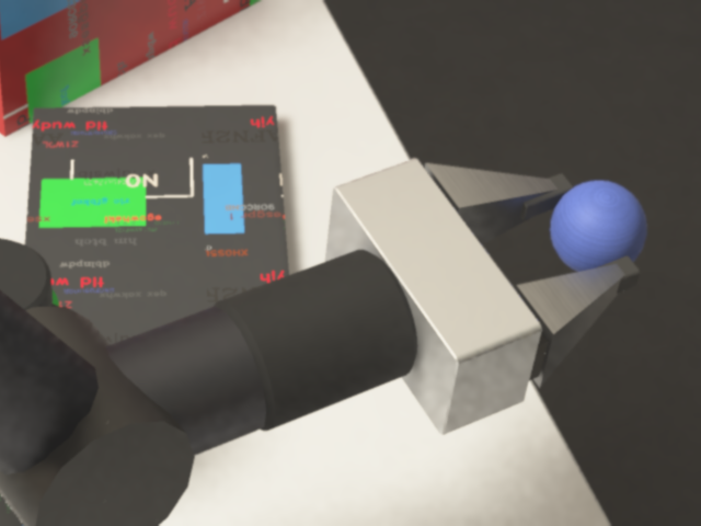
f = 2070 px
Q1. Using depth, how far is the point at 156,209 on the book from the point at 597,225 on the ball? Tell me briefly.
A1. About 33.3 centimeters, straight-line.

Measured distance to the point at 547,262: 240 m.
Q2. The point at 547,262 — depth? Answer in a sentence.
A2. 240 m can't be right. It looks like about 240.8 centimeters.

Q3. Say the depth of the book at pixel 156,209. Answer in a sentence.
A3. That's 110.3 centimeters.

